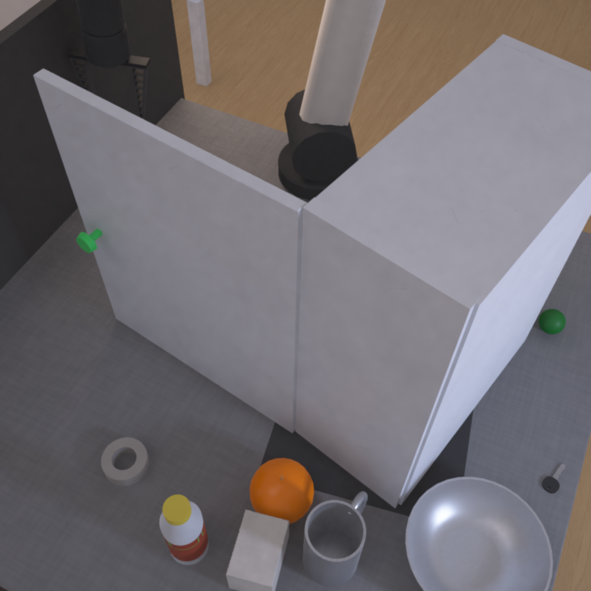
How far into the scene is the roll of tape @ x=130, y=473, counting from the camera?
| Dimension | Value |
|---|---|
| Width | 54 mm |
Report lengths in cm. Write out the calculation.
True size ~ 5.4 cm (as stated)
Edge pixels: (104, 472), (146, 451)
Size in pixels = sqrt((146 - 104)**2 + (472 - 451)**2) = 47 px
Focal length ~ 680 px
Depth = focal length * true size / size in pixels = 680 * 5.4 / 47 = 78.1 cm
